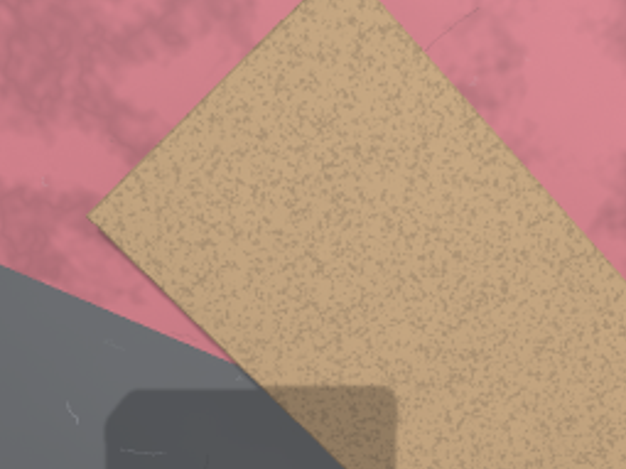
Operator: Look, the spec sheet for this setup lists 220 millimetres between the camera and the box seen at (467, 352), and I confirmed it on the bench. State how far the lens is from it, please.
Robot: 220 millimetres.
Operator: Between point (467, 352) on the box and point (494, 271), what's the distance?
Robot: Around 25 millimetres.
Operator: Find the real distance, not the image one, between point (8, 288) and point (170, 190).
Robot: Around 70 millimetres.
